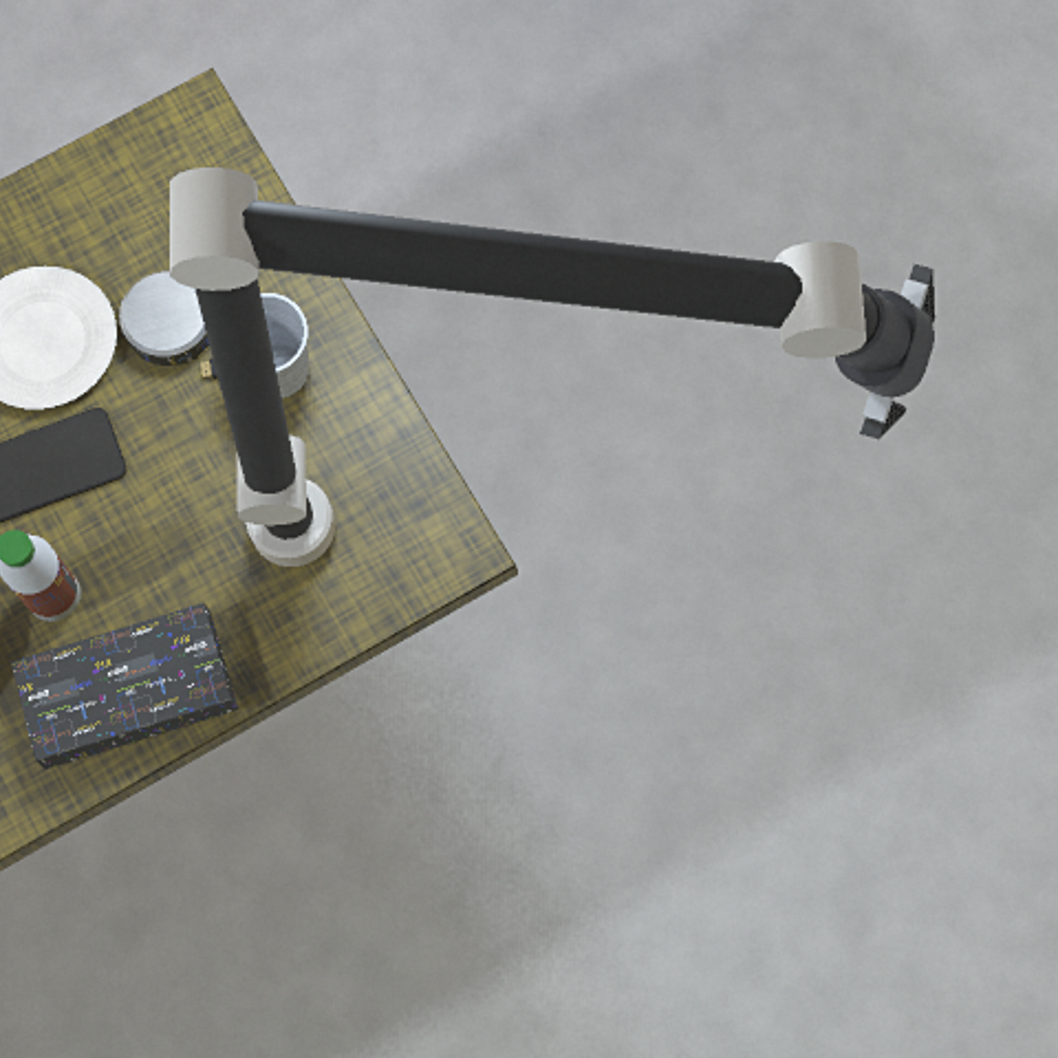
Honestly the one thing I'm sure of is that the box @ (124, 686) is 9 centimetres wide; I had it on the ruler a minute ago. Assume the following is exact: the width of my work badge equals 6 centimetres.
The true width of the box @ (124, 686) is 9 centimetres.
